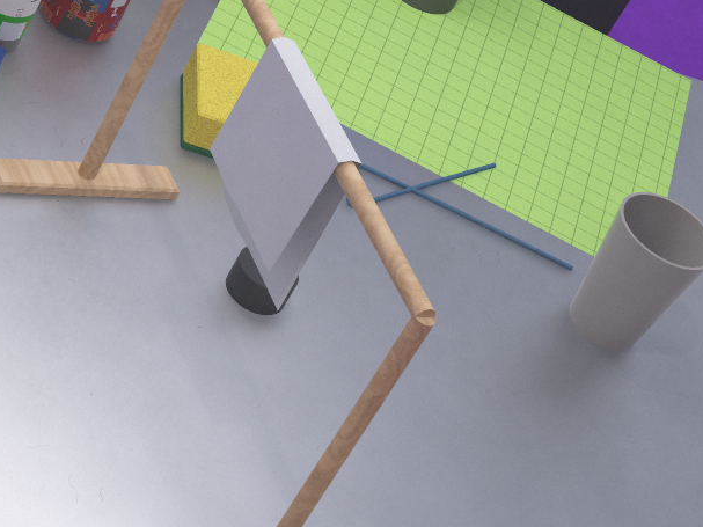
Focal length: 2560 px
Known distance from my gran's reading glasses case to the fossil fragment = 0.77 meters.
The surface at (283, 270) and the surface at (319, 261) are 0.28 meters apart.
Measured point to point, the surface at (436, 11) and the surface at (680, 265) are 0.45 meters apart.
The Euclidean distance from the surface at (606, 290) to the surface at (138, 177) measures 0.4 meters.
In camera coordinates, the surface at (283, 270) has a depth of 1.79 meters.
